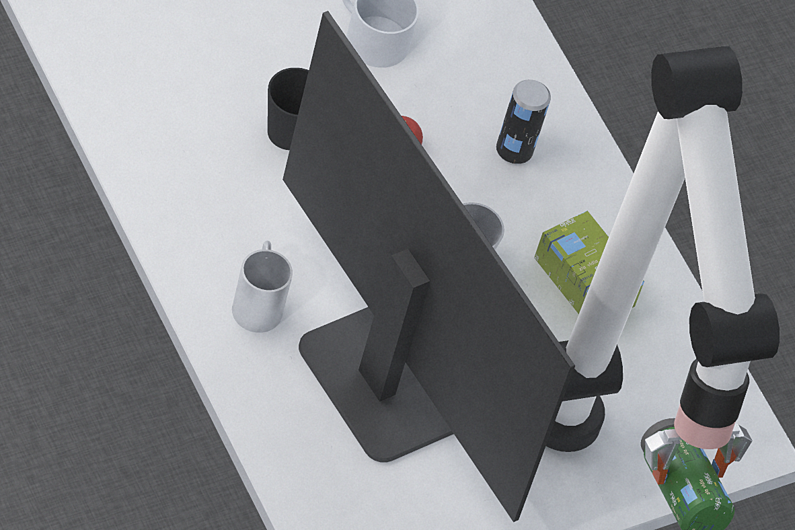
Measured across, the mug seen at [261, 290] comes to 0.07m.
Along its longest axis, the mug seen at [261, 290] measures 0.11m.
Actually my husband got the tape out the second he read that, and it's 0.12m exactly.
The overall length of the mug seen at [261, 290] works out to 0.12m.
